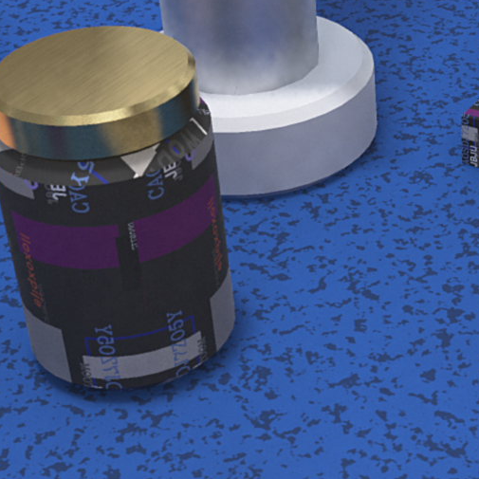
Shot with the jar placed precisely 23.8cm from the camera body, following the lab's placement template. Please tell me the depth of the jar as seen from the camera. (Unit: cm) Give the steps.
Distance = 23.8 cm, as given
No estimate is needed, so the answer is 23.8 cm.
